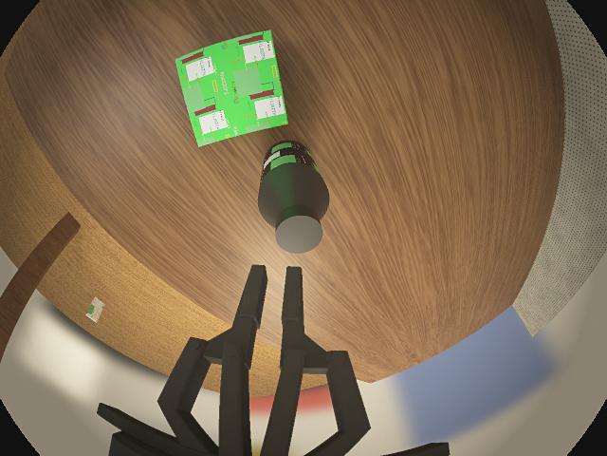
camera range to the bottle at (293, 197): 14.3 cm
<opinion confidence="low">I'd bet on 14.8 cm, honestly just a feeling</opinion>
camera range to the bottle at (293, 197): 14.3 cm
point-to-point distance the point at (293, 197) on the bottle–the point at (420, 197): 24.4 cm
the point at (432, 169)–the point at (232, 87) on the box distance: 27.9 cm
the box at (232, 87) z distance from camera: 14.6 cm
